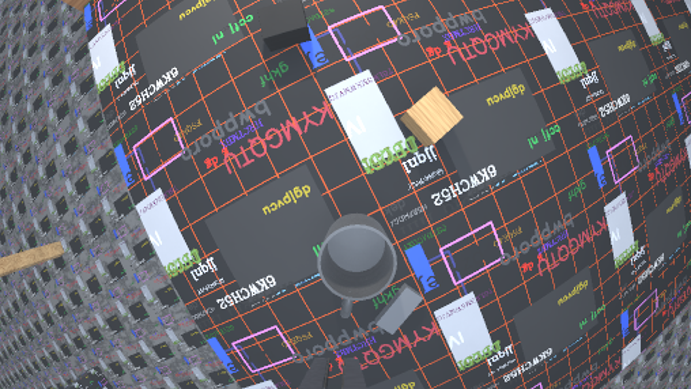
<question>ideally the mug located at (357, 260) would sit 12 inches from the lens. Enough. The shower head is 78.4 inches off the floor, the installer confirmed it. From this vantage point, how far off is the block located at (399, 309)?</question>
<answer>14.5 inches</answer>
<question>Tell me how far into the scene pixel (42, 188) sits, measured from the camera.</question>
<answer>43.8 inches</answer>
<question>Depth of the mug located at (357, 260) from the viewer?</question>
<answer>14.8 inches</answer>
